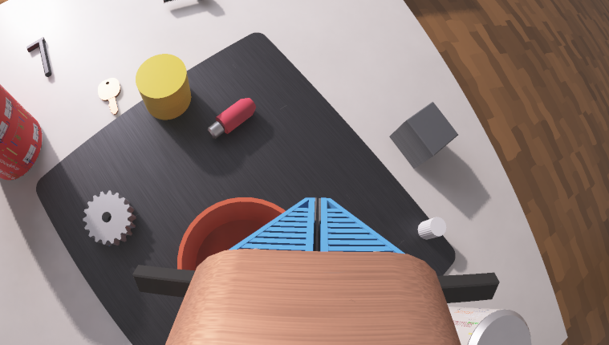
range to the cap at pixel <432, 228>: 0.315 m
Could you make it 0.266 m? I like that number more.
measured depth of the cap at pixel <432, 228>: 0.315 m
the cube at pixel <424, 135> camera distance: 0.324 m
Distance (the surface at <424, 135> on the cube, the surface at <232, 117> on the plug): 0.184 m
